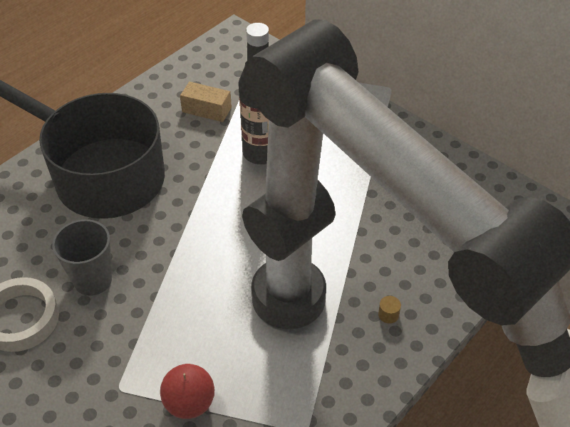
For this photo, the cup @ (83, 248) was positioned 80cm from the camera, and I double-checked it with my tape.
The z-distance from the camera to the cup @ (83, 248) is 80cm.
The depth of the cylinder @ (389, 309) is 77cm.
